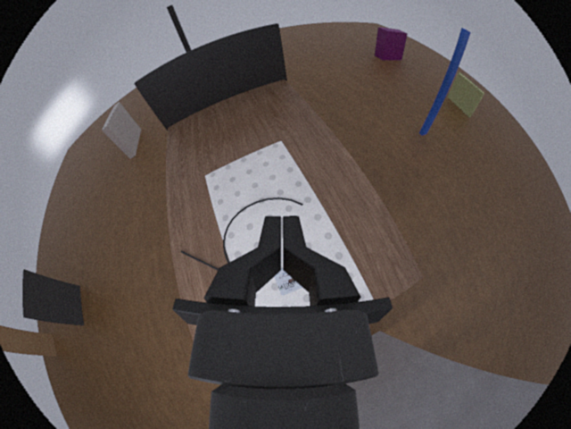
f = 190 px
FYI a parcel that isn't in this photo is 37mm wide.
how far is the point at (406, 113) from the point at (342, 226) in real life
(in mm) 1656
